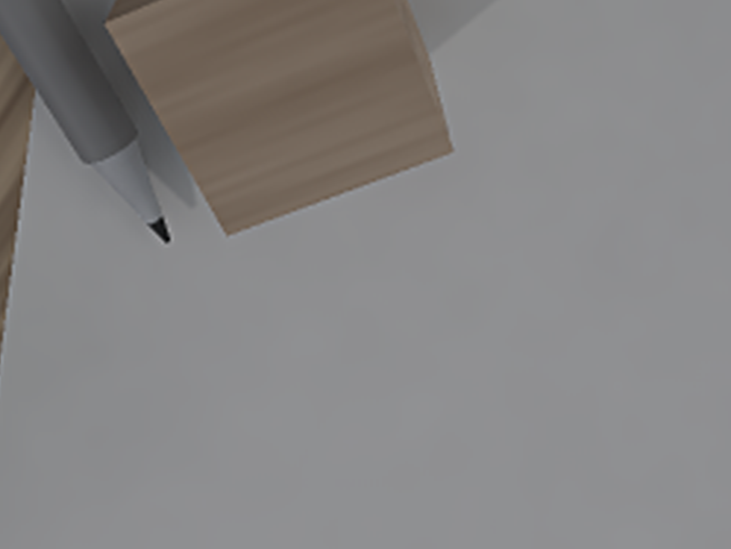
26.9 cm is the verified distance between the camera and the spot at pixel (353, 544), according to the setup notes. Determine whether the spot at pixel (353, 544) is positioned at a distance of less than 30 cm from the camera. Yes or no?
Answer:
Yes.
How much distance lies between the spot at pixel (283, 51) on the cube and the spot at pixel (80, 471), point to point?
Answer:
14.6 cm.
